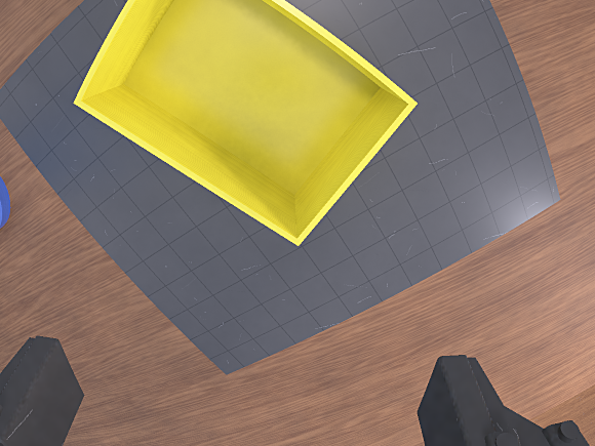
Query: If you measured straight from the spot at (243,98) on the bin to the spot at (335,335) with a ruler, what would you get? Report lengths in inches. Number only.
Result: 11.5
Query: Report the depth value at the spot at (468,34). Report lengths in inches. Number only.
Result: 12.6
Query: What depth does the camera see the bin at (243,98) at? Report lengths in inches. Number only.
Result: 13.5
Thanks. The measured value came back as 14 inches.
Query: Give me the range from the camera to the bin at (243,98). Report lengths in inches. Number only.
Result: 14
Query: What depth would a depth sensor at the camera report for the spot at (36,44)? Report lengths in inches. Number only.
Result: 12.6
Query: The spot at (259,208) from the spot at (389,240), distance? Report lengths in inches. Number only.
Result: 6.8
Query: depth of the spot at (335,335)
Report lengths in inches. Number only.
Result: 19.3
